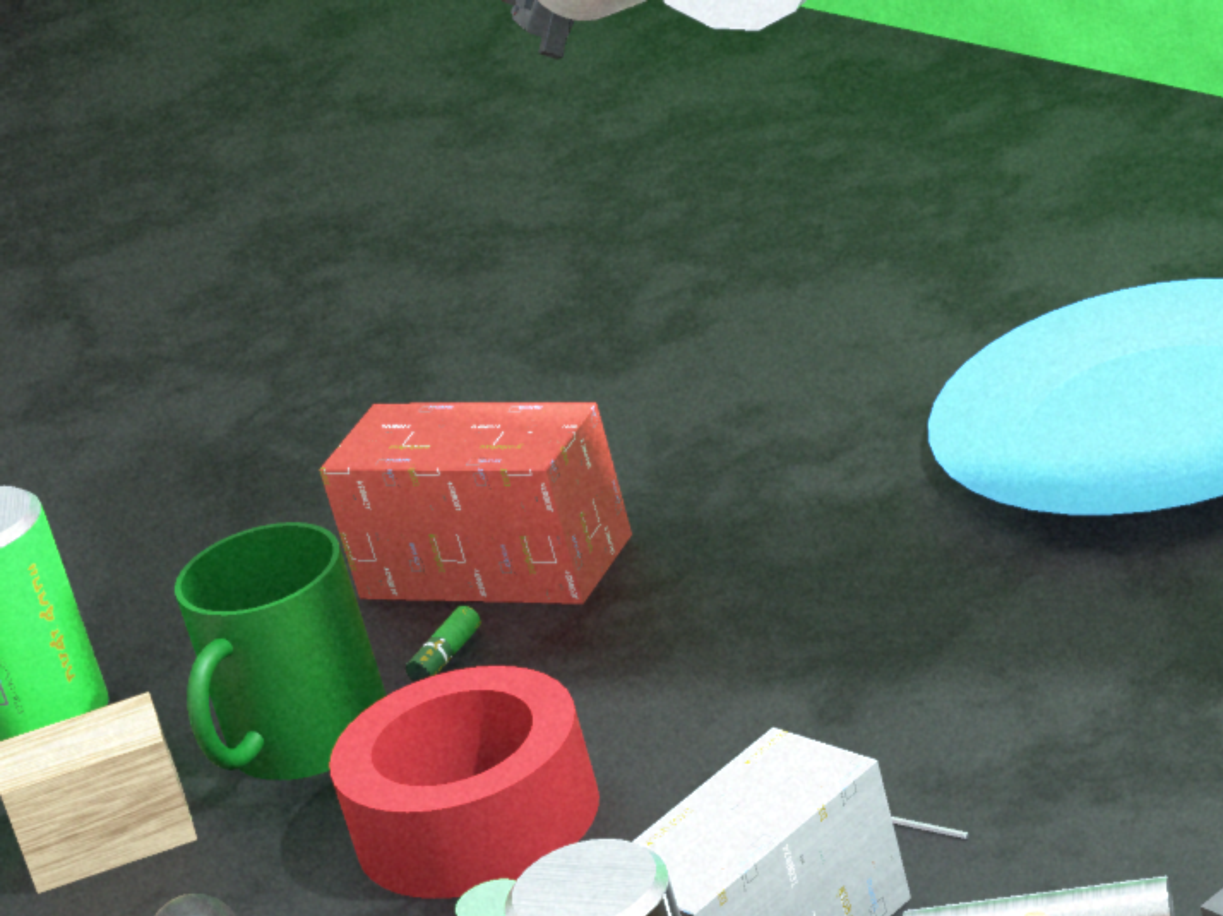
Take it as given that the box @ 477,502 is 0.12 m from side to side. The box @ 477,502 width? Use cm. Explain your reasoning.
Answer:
True size ≈ 12.0 cm (your figure)
There's nothing to calculate: the width is 12.0 cm.
